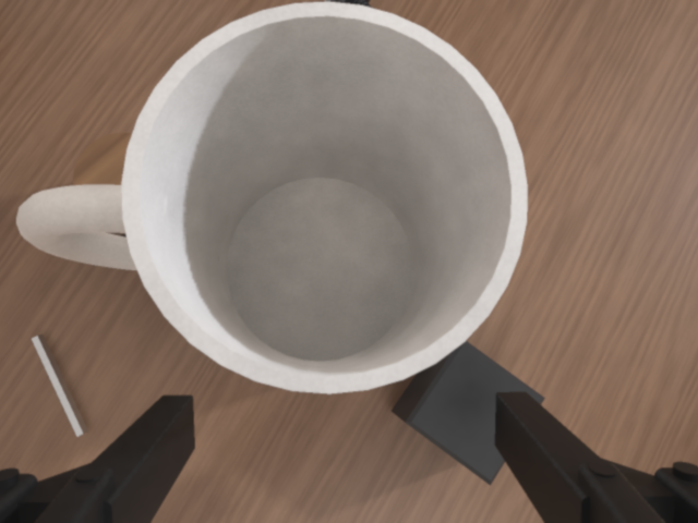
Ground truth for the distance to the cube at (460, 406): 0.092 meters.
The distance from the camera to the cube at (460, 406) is 0.092 meters.
